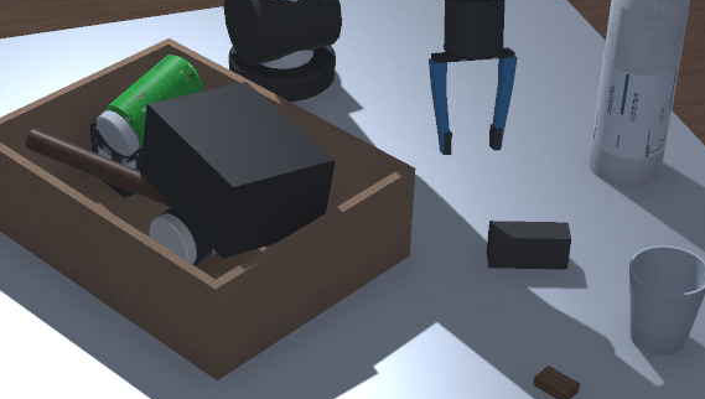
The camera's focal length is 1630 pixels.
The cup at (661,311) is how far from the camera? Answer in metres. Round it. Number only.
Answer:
1.7
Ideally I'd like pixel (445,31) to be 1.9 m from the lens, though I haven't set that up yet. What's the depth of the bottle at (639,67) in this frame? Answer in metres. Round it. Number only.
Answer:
1.9
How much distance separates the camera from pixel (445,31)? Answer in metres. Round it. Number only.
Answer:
1.7
